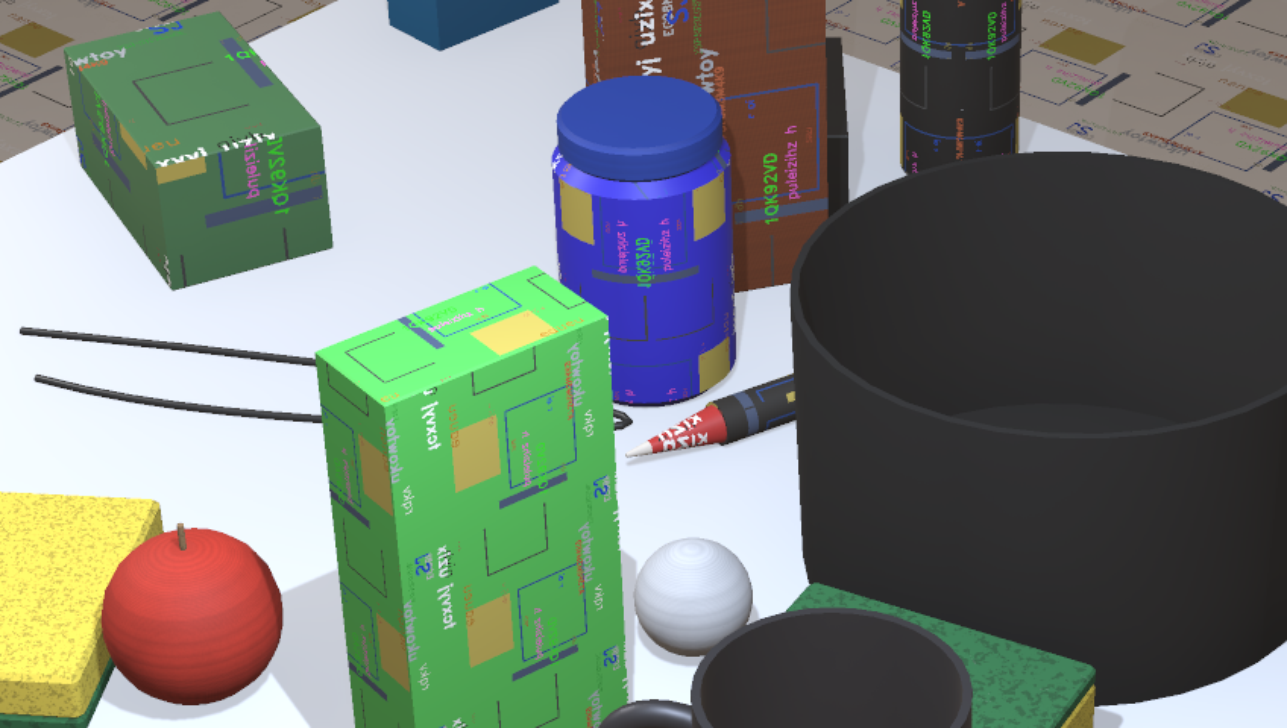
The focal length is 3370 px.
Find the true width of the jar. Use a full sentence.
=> Width-wise, the jar comes in at 69 millimeters.
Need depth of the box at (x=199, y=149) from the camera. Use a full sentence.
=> The range from the camera to the box at (x=199, y=149) is 1432 millimeters.
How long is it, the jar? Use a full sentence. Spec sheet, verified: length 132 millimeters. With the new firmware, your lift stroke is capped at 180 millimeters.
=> The overall length of the jar works out to 132 millimeters.
